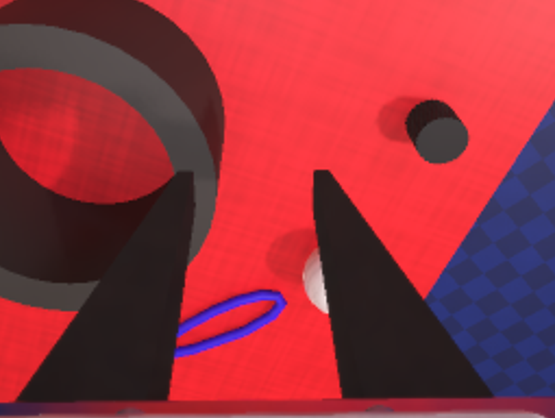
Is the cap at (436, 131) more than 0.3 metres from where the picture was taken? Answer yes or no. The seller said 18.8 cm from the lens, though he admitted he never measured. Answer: No.
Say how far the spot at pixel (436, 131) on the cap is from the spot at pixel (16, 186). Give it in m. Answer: 0.158 metres.
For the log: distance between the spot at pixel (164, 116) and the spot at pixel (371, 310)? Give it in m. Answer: 0.083 metres.
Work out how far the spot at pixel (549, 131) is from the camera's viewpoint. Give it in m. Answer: 0.22 metres.
